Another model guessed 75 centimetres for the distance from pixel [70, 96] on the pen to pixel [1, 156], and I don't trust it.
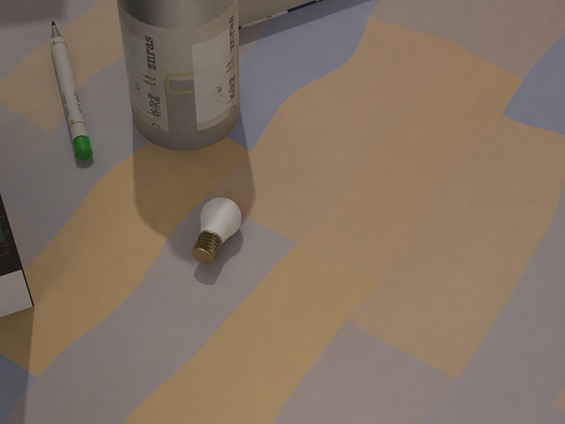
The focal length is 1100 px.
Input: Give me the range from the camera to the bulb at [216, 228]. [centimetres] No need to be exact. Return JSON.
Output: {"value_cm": 54}
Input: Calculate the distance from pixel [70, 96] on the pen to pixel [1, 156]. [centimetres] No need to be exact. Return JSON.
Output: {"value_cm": 5}
